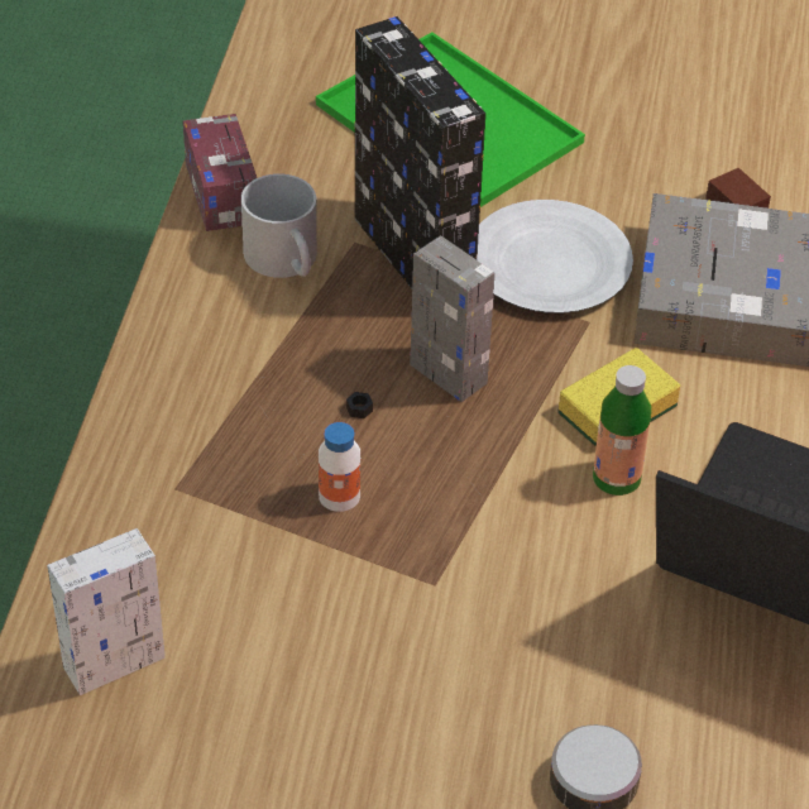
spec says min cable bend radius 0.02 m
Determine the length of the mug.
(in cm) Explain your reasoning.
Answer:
Depth ~ 247.3 cm
Opposite edges: (279, 173), (279, 277)
Span in the image = 277 - 173 = 104 px
Focal length ~ 2160 px
True span = depth * span in the image / focal length = 247.3 * 104 / 2160 = 11.9 cm
